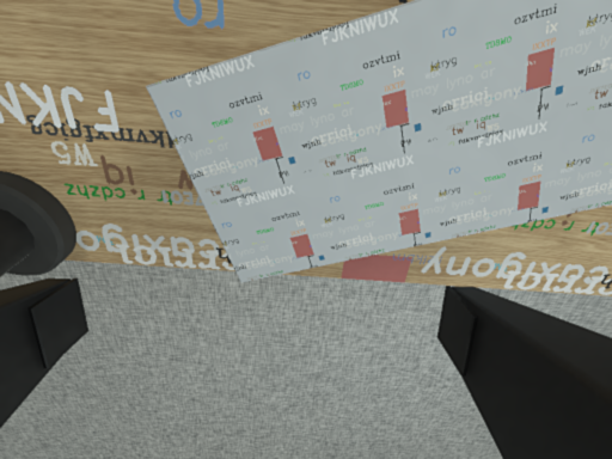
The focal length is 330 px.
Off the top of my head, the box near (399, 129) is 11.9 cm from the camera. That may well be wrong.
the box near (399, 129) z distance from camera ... 14.9 cm.
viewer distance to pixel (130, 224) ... 27.4 cm.
